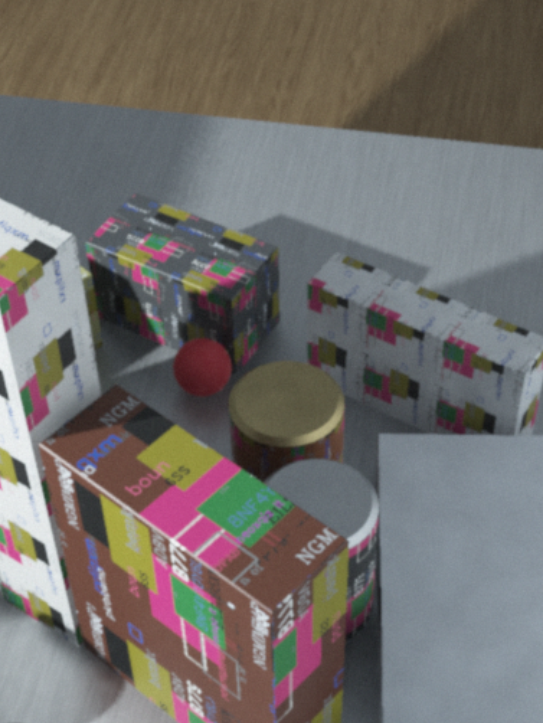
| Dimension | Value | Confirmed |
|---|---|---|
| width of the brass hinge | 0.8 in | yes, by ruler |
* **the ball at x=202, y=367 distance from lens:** 39.7 in
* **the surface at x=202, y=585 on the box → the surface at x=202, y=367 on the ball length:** 12.9 in
